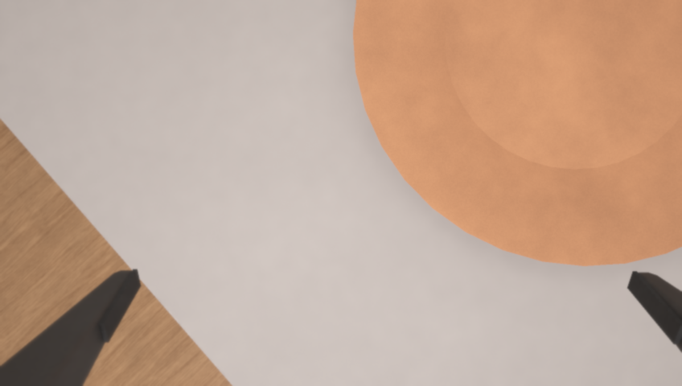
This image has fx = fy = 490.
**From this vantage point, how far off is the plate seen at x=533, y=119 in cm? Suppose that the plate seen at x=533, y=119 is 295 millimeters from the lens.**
29.5 centimetres.

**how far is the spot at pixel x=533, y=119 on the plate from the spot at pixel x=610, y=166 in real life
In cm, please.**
5.3 centimetres.

